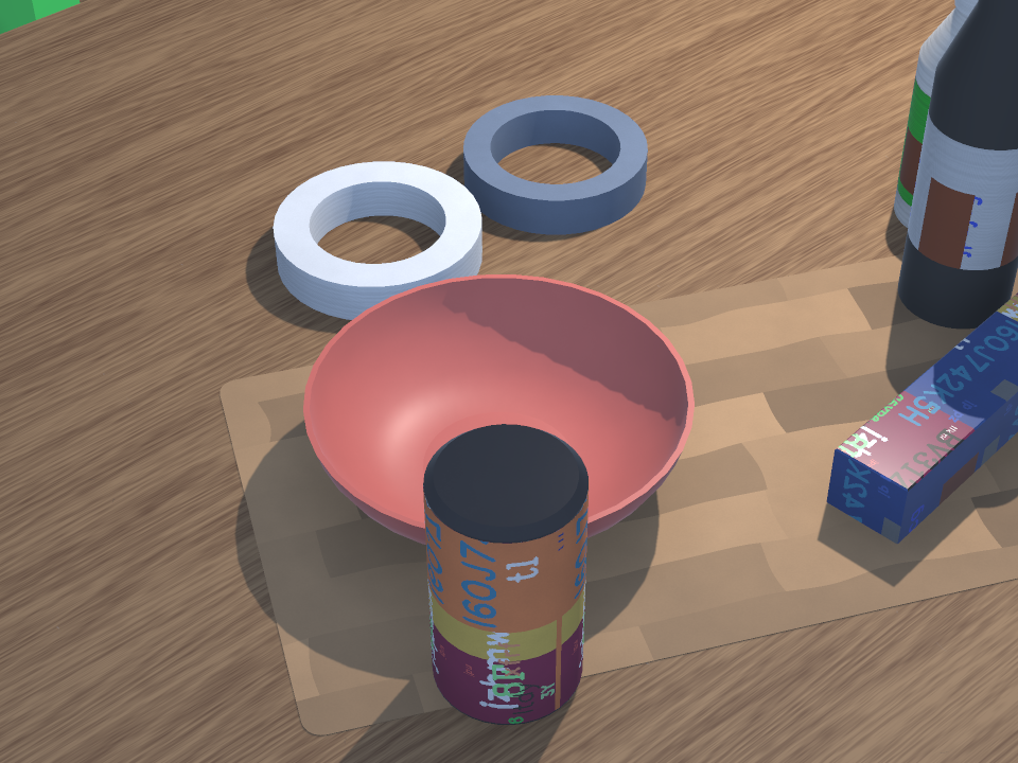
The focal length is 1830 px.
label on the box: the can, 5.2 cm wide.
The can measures 5.2 cm across.
